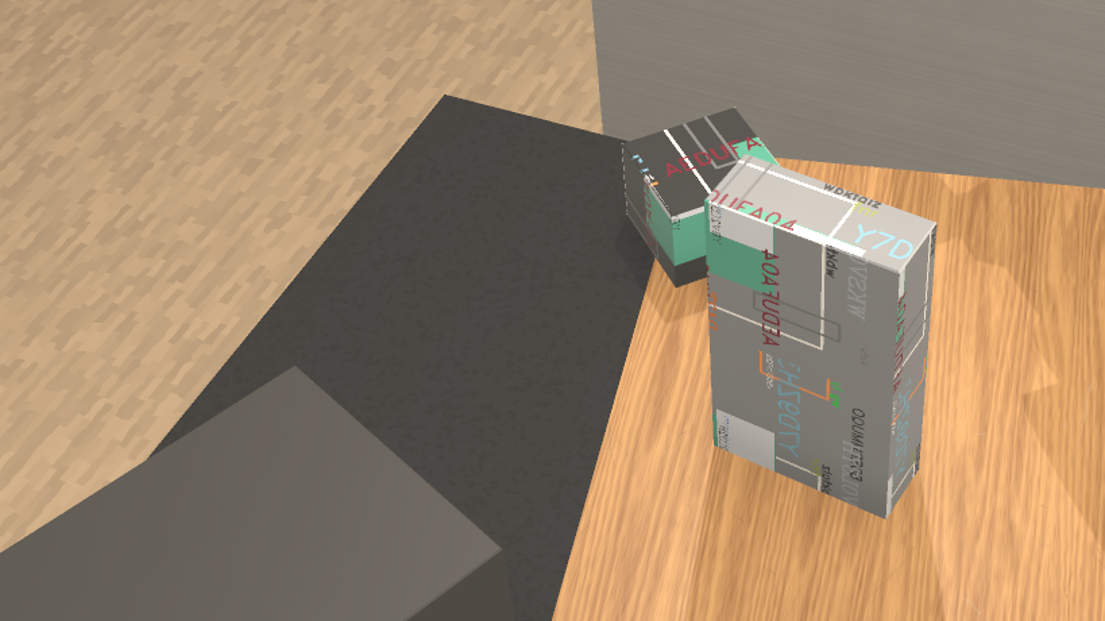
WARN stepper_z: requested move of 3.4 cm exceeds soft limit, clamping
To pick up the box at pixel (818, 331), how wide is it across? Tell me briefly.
About 10.3 cm across.

